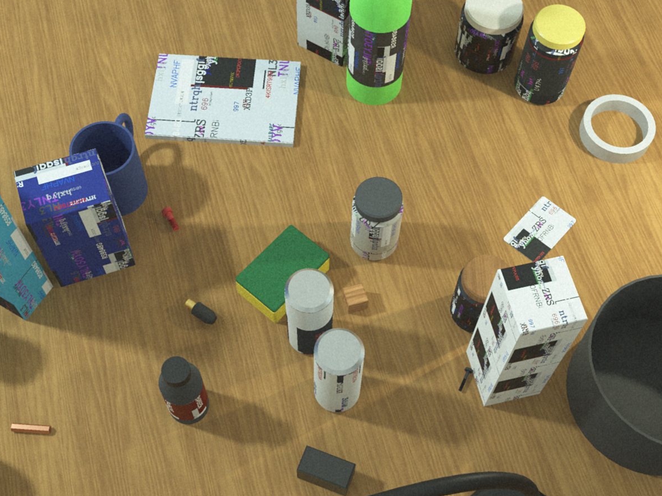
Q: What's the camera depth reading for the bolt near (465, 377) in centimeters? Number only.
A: 111.4
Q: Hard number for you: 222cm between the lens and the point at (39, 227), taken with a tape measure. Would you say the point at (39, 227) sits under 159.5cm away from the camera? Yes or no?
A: No
